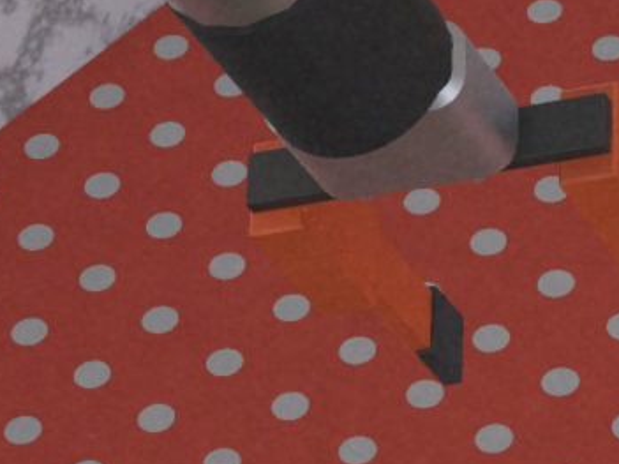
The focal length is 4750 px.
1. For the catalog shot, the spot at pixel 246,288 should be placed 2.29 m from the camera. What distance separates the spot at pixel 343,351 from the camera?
approximately 1.79 m
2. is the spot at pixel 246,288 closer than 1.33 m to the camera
no
